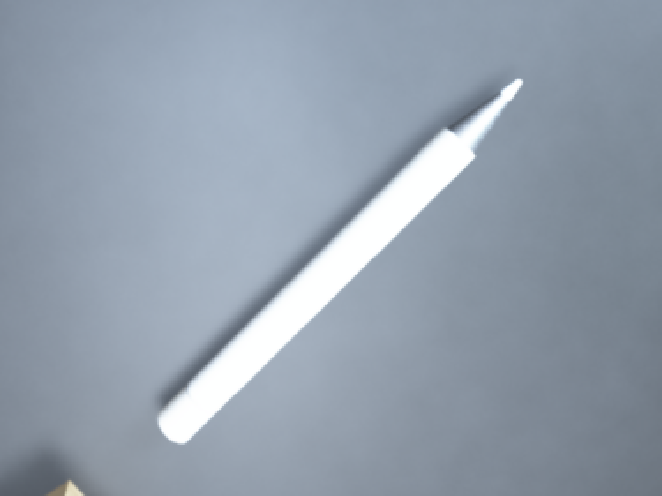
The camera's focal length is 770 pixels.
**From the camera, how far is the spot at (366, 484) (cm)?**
Roughly 23.6cm.

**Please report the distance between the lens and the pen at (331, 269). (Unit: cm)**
Roughly 20.1cm from the viewpoint.

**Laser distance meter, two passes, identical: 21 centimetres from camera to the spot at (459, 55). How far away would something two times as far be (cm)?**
It works out to 42cm.

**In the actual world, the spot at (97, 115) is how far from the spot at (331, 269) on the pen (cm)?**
7.5cm

